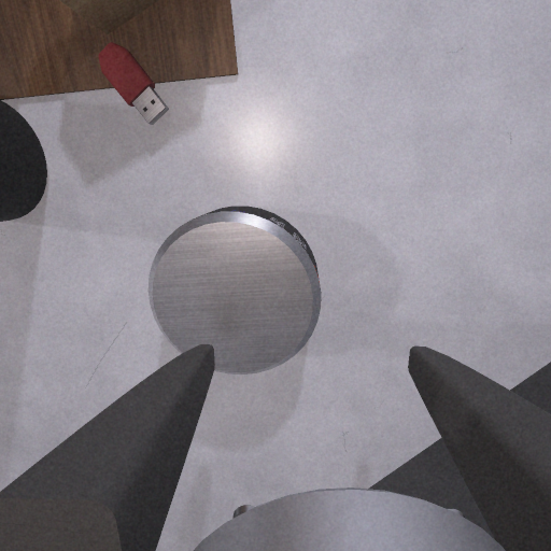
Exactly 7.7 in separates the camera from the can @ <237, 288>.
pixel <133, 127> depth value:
8.5 in
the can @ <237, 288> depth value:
7.7 in
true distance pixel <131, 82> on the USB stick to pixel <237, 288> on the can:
5.7 in
